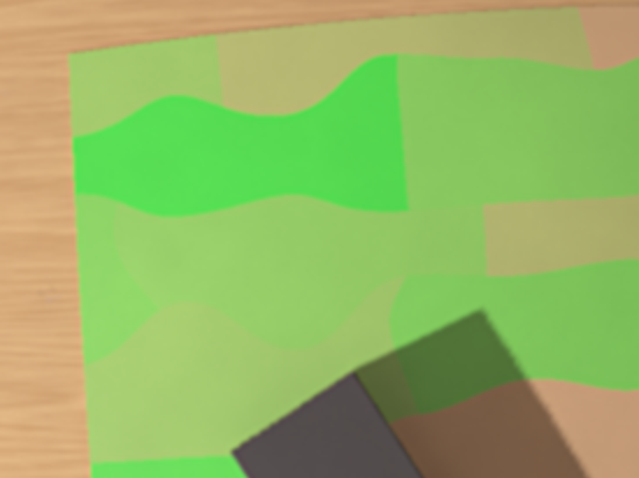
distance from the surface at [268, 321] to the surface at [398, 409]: 0.052 metres
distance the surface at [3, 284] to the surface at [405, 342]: 0.14 metres
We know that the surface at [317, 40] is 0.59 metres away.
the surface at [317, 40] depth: 0.59 metres
